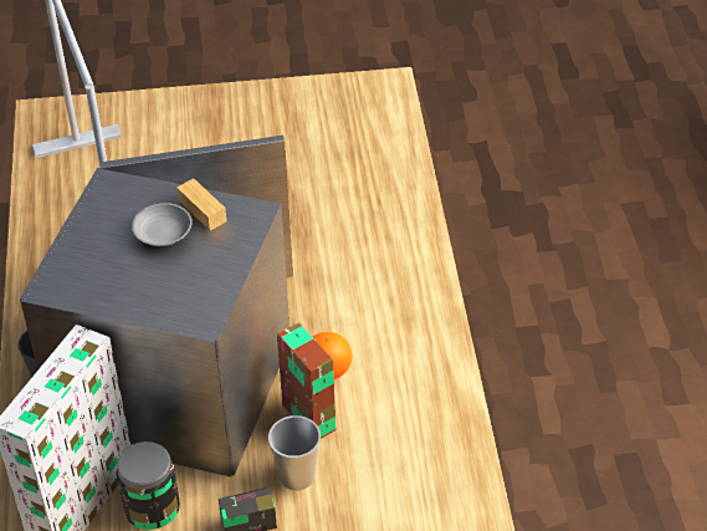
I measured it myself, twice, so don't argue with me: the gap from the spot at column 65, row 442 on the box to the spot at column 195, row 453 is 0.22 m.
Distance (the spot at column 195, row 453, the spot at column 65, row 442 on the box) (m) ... 0.22
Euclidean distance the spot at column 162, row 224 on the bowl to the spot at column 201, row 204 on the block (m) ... 0.06
